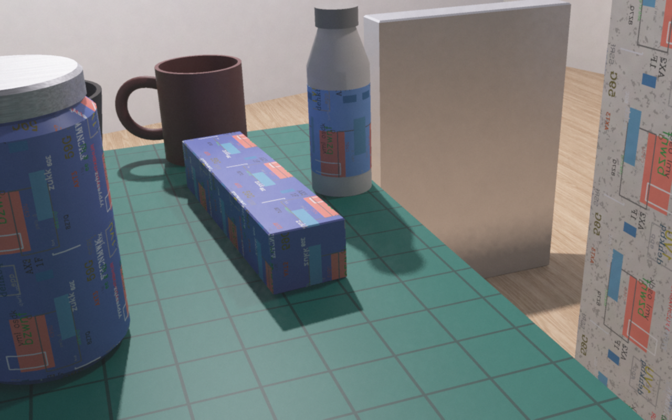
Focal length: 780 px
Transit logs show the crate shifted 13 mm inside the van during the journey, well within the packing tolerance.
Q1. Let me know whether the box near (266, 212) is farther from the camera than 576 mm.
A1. nope

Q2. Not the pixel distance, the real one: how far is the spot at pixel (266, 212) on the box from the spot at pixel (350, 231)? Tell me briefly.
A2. Approximately 81 mm.

